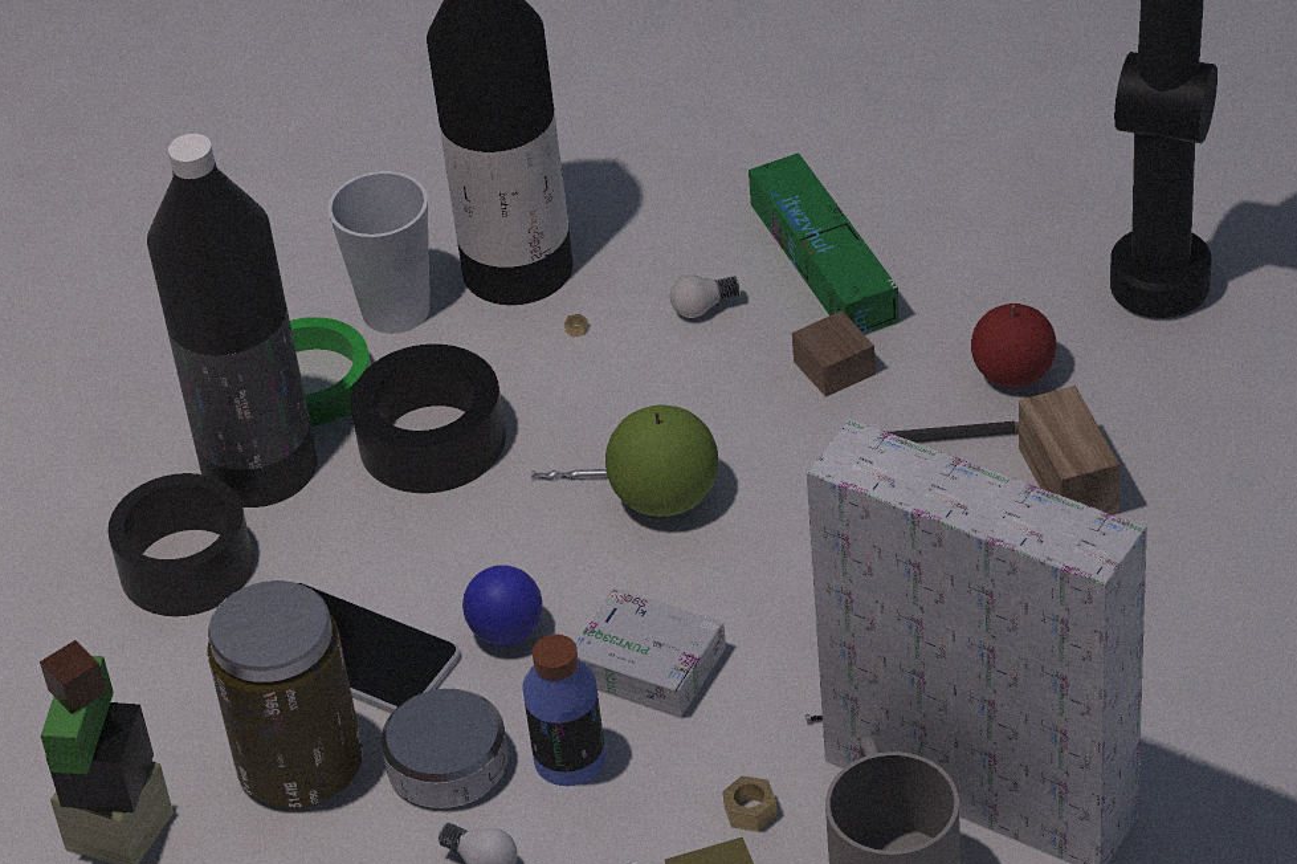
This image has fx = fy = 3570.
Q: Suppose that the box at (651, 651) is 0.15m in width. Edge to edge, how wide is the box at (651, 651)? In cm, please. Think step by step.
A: Actual size ≈ 15.0 cm, as given
Answer: 15.0 cm
